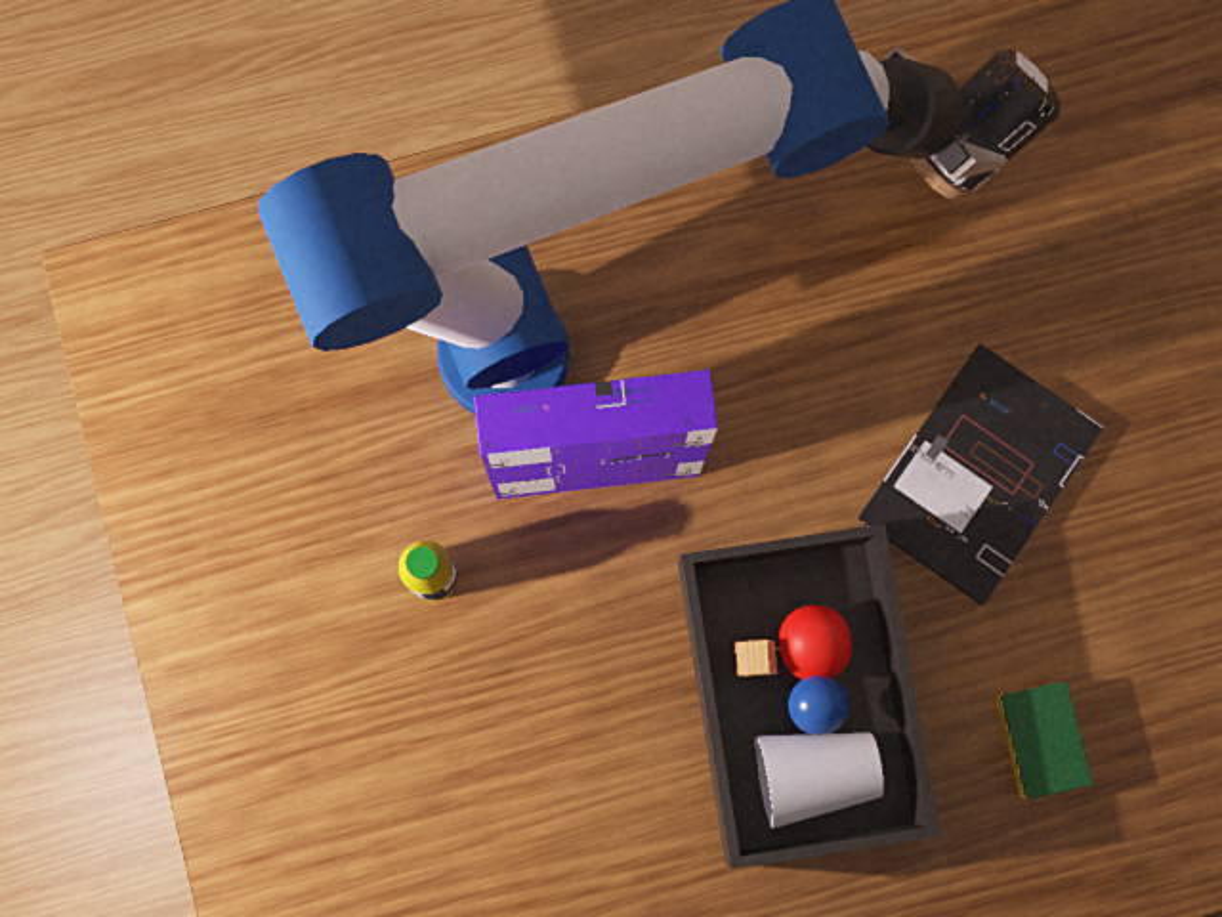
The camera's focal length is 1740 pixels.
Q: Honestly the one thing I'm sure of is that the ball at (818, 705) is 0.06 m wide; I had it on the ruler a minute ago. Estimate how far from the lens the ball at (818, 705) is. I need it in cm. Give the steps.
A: True size = 6.0 cm (your figure)
Opposite edges: (789, 705), (846, 705)
Size in the image = 846 - 789 = 57 px
Depth = focal length · true size / size in the image = 1740 · 6.0 / 57 = 183.2 cm
